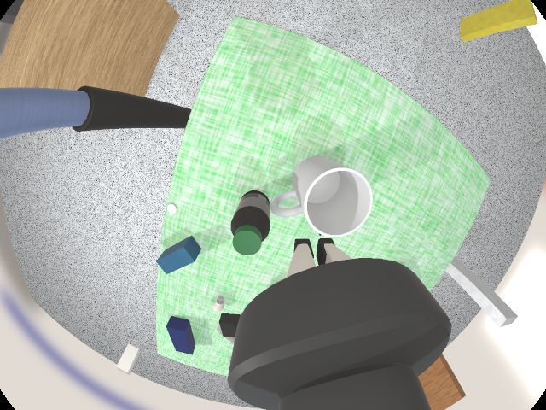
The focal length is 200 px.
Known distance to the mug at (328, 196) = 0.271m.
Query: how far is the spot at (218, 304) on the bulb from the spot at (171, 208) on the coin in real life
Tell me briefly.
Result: Straight line: 0.18m.
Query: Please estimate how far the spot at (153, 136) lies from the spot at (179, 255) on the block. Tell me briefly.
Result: 1.024m
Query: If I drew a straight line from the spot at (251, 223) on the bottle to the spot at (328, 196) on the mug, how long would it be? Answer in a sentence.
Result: I get 0.129m.
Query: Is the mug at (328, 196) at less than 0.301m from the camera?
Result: Yes.
